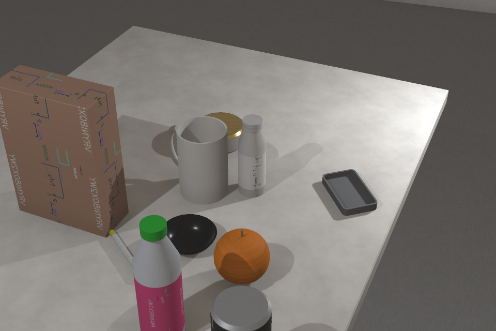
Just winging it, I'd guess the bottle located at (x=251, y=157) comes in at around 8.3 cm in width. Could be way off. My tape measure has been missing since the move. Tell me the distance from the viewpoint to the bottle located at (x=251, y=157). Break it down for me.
Real size ≈ 4.1 cm
Opposite edges: (238, 155), (265, 155)
Size in the image = 265 - 238 = 27 px
Focal length ≈ 720 px
Distance = focal length × real size / size in the image = 720 × 4.1 / 27 = 109.3 cm
